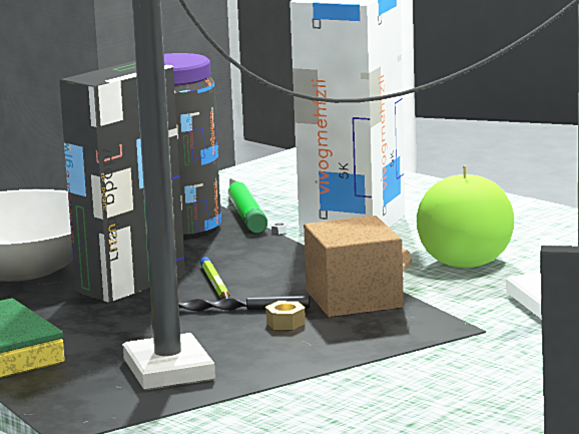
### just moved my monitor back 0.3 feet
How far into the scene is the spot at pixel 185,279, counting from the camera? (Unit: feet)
5.1 feet

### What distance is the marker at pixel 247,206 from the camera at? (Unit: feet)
5.6 feet

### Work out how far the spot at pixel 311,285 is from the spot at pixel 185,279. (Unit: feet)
0.4 feet

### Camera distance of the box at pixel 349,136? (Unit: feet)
5.4 feet

